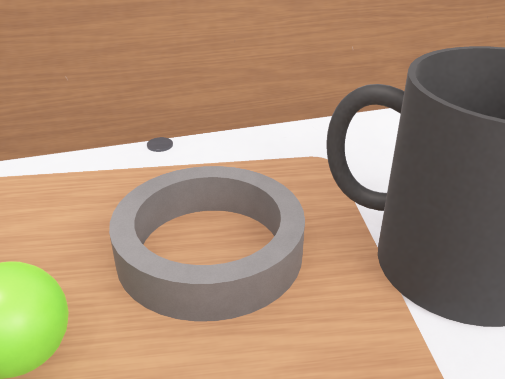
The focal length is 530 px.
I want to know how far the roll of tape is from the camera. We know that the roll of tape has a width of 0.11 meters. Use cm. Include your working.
Real size ≈ 11.0 cm (given)
Endpoints: (111, 244), (303, 244)
Size in pixels = 303 - 111 = 192 px
Distance = focal length × real size / size in pixels = 530 × 11.0 / 192 = 30.4 cm
